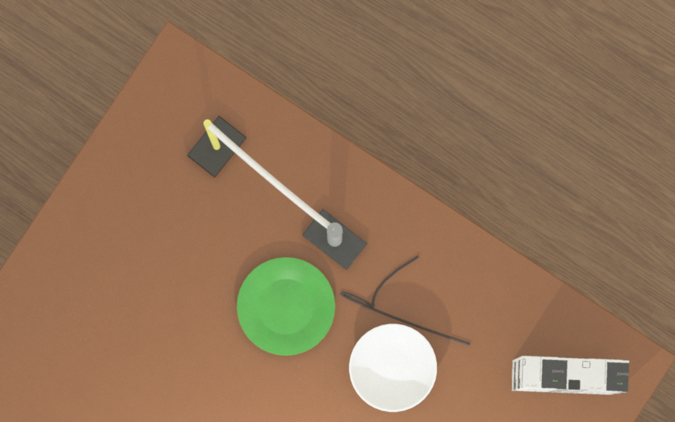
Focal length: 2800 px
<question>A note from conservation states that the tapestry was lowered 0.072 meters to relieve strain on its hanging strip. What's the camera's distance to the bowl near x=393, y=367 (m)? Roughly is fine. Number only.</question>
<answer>5.3</answer>
